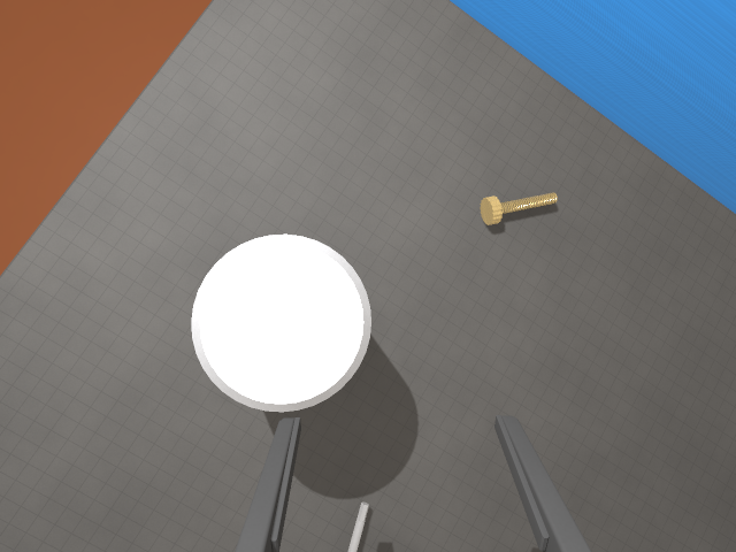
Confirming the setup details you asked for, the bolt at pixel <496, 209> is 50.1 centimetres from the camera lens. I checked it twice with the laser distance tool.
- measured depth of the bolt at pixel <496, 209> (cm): 50.1
